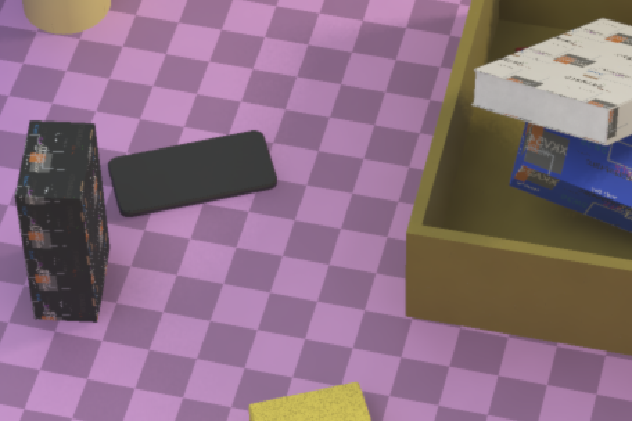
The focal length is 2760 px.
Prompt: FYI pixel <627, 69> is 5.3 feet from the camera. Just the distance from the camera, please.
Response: 5.3 feet

